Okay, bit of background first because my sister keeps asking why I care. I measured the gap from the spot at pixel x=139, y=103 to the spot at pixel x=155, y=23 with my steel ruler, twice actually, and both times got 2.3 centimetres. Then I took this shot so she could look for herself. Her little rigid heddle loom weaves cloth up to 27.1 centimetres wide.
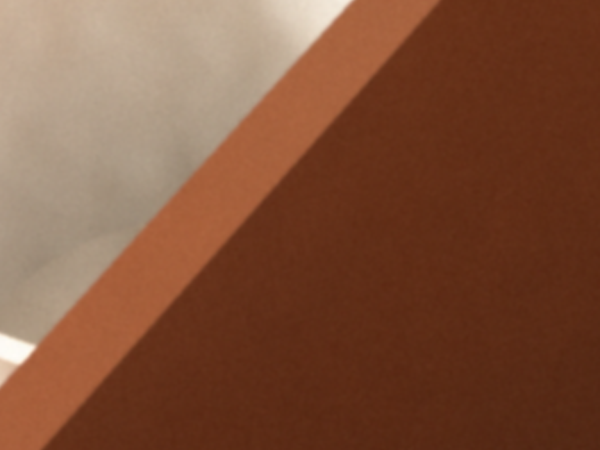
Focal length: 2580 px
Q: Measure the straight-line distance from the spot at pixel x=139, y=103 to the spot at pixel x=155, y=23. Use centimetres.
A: I get 2.3 centimetres.
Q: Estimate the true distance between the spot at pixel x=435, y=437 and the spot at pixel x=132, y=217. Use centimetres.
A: Straight line: 16 centimetres.
